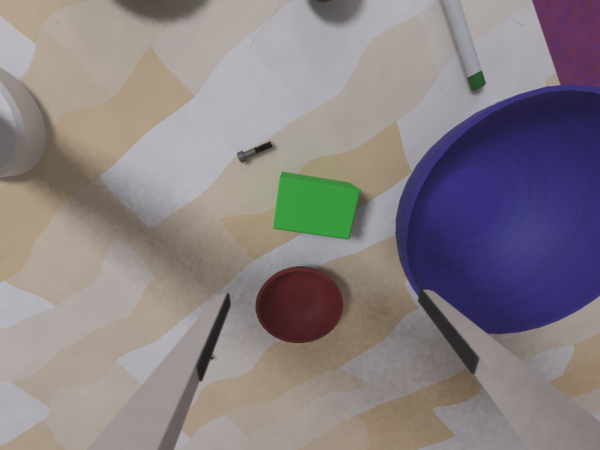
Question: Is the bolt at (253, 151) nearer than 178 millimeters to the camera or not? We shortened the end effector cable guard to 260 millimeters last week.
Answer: No.

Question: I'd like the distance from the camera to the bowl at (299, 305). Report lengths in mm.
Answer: 261

